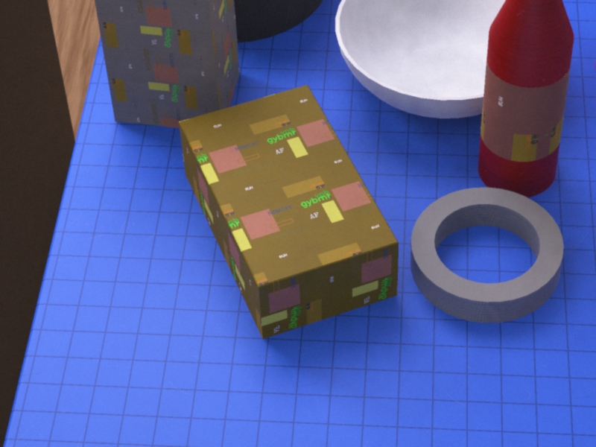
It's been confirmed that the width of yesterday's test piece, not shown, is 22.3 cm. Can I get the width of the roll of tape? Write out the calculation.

Depth ~ 110.8 cm
Opposite edges: (410, 255), (562, 255)
Span in the image = 562 - 410 = 152 px
Focal length ~ 1550 px
Actual span = depth * span in the image / focal length = 110.8 * 152 / 1550 = 10.9 cm
